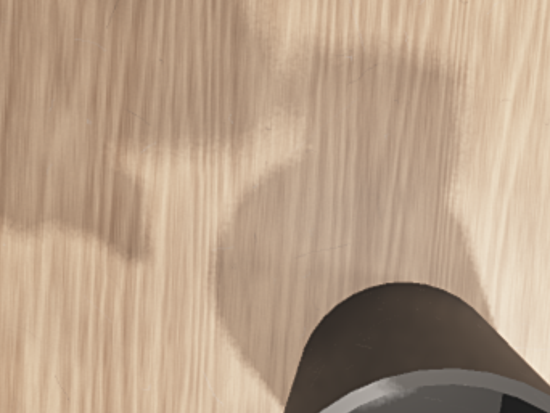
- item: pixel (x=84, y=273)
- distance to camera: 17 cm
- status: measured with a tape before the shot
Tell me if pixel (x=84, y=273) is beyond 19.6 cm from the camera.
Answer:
nope
